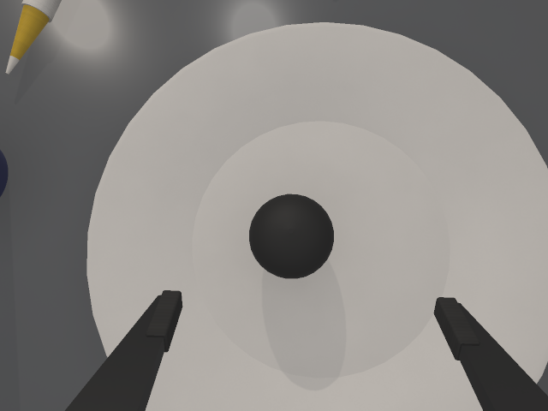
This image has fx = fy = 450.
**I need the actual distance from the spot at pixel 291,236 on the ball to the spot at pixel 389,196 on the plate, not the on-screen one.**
approx. 74mm

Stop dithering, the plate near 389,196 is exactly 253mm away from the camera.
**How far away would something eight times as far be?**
2024mm

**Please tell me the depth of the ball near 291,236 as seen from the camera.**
approx. 209mm

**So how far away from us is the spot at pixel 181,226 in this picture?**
approx. 254mm

